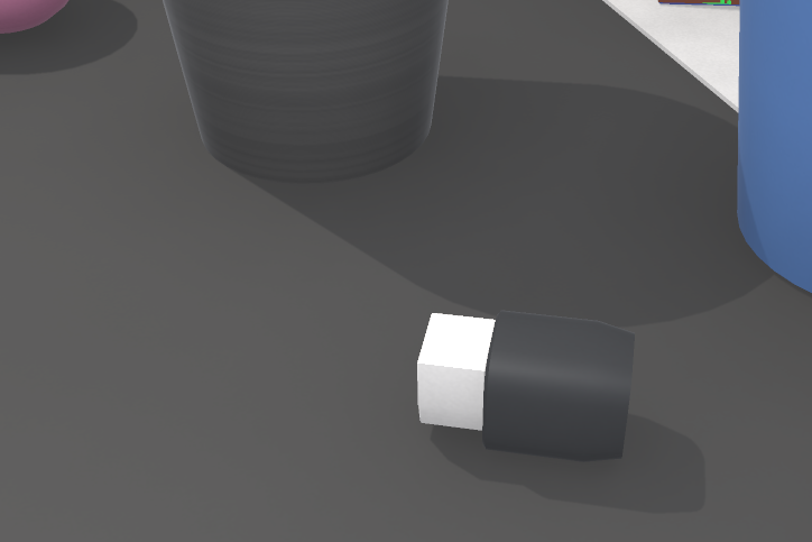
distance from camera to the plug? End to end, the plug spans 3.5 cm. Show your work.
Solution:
True size: about 3.5 cm, as given
Edges: (417, 372), (629, 395)
Size in pixels = sqrt((629 - 417)^2 + (395 - 372)^2) = 213 px
Focal length: about 1200 px
Depth = focal length * true size / size in pixels = 1200 * 3.5 / 213 = 19.7 cm
